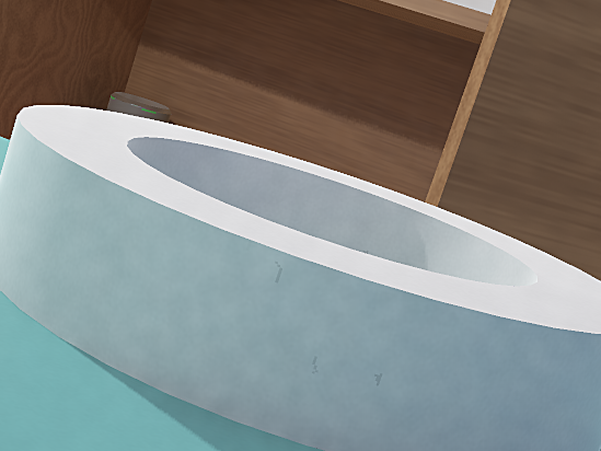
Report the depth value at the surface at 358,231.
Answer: around 25 cm
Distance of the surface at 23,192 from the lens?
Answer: around 18 cm
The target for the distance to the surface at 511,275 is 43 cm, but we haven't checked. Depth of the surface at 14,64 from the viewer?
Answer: around 121 cm
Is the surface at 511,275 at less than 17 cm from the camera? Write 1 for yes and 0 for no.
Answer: 0
